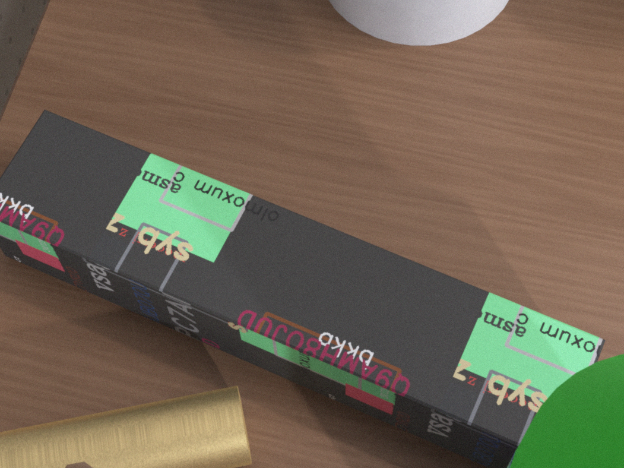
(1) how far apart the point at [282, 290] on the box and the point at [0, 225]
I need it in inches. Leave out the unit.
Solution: 4
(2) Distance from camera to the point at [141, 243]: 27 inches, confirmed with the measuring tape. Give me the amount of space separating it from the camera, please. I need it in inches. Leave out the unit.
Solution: 27
